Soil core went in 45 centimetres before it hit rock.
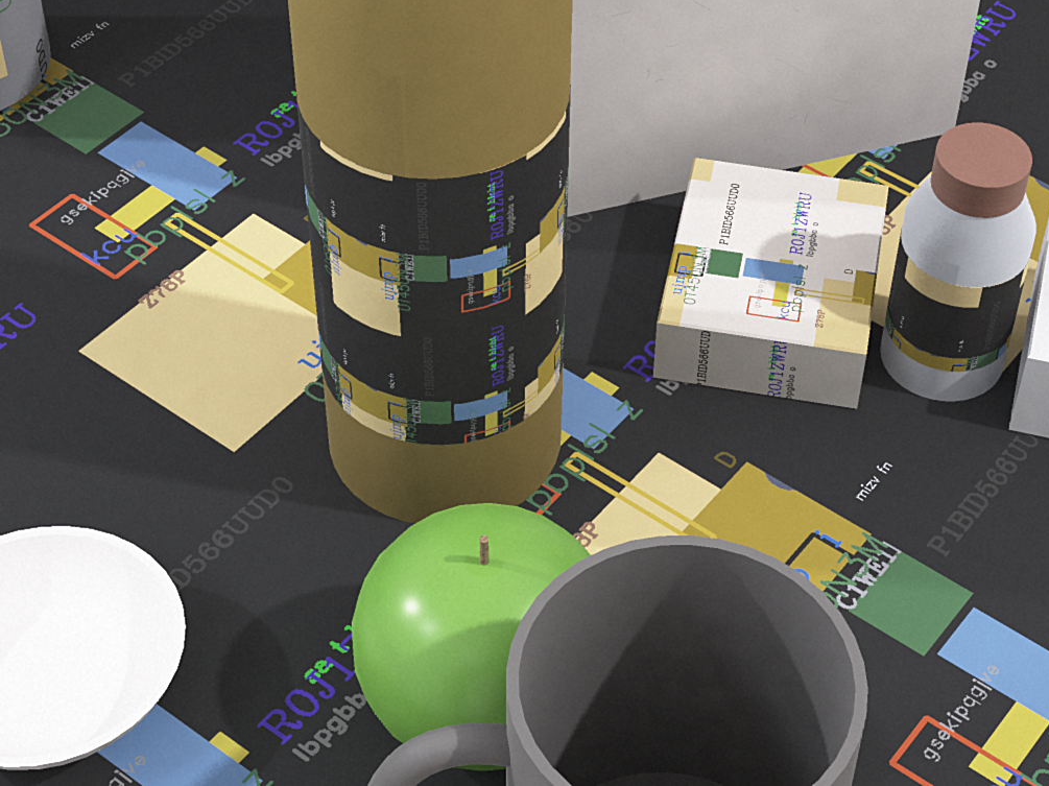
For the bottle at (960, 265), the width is 4 centimetres.
